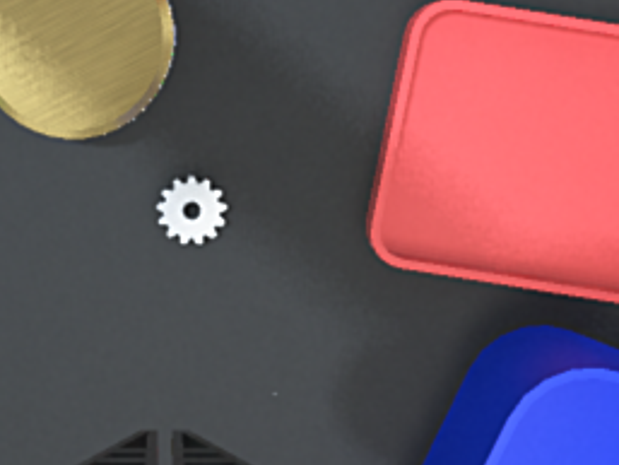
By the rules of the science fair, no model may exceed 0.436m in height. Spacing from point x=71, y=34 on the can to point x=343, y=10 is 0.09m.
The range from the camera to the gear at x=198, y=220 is 0.299m.
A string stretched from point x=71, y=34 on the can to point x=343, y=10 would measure 0.09m.
